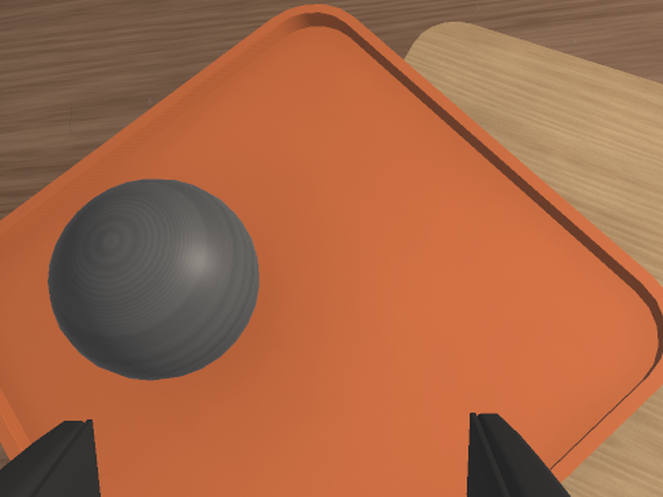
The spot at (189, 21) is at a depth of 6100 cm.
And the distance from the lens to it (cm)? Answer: That 6100 cm doesn't fit this picture. I'd estimate 26.4 cm.
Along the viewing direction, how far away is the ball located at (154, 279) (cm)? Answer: Depth: 15.9 cm.
